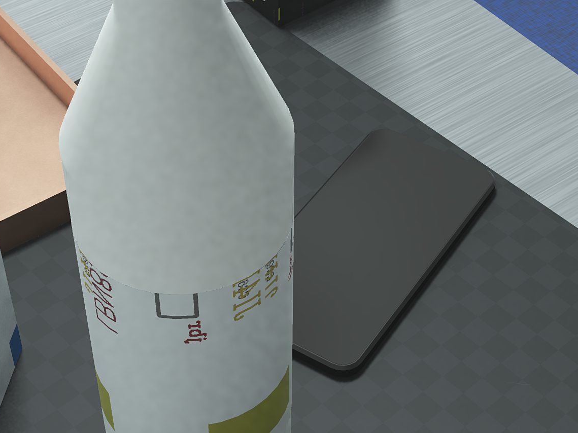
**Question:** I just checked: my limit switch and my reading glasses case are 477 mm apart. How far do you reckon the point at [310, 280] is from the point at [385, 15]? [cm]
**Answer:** roughly 22.4 cm

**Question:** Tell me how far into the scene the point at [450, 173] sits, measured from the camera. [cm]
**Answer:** roughly 66.4 cm

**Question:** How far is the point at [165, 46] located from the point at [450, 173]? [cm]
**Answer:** roughly 31.5 cm

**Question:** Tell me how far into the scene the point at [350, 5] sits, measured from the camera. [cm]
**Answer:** roughly 77.8 cm

